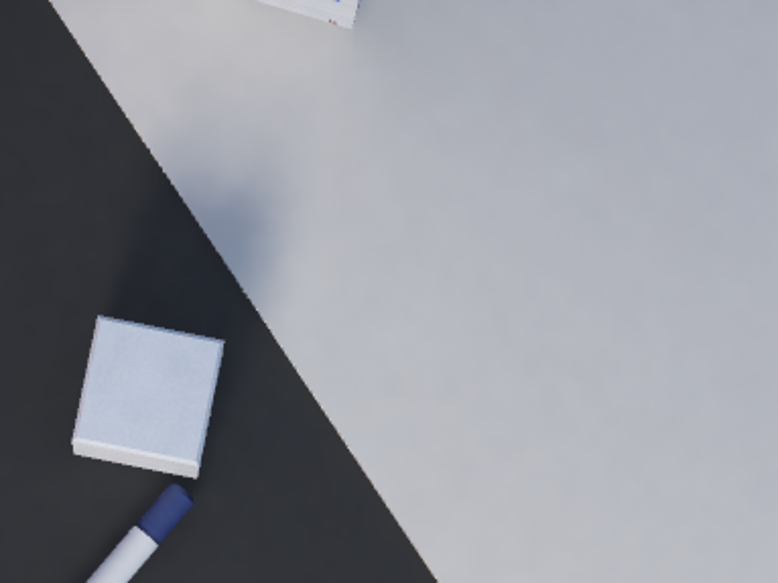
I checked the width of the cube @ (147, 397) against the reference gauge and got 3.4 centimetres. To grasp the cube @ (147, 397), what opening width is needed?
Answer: 3.4 centimetres
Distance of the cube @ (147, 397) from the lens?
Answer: approx. 103.3 centimetres
